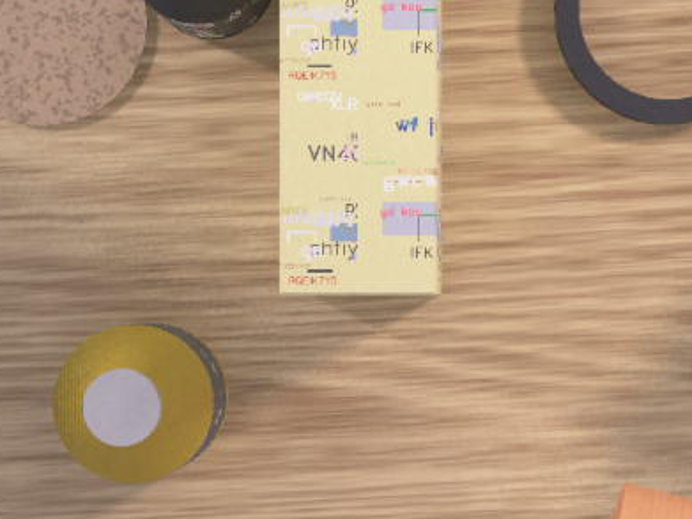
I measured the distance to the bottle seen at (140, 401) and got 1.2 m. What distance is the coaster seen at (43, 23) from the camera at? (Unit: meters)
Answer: 1.32 m
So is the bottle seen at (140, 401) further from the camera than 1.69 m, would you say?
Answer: no
